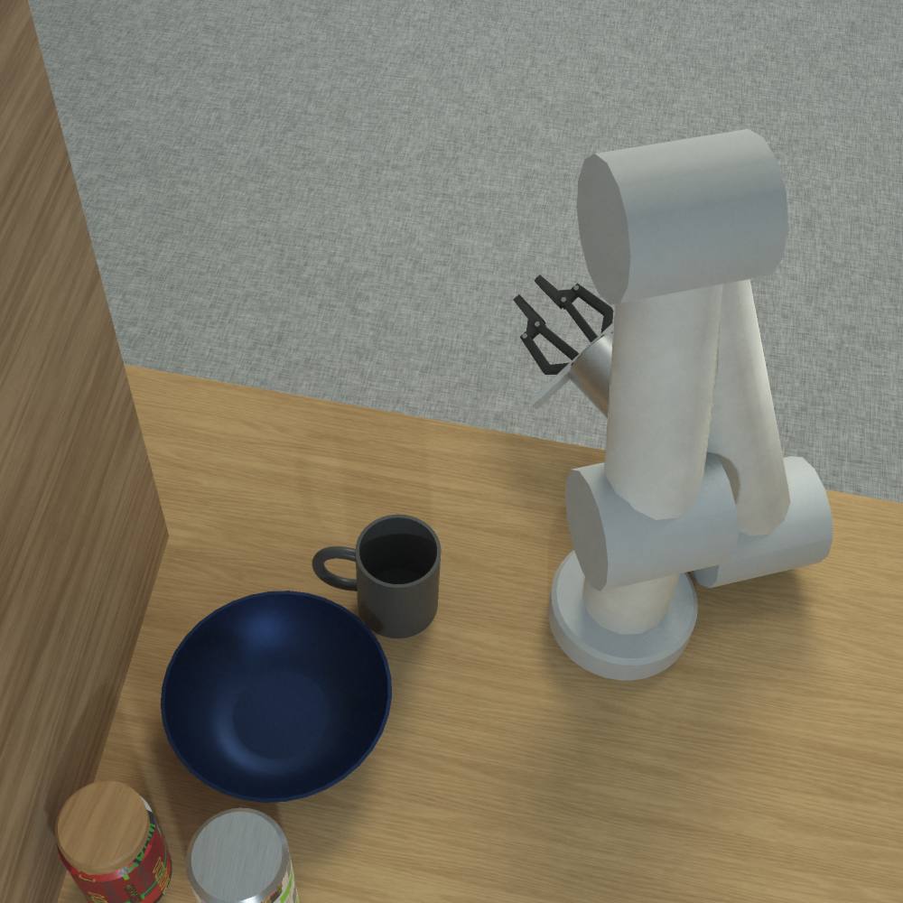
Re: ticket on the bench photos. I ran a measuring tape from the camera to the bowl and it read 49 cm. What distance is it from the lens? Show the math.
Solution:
Distance from the camera ≈ 49.0 cm (your figure)
There's nothing to calculate: the depth is 49.0 cm.
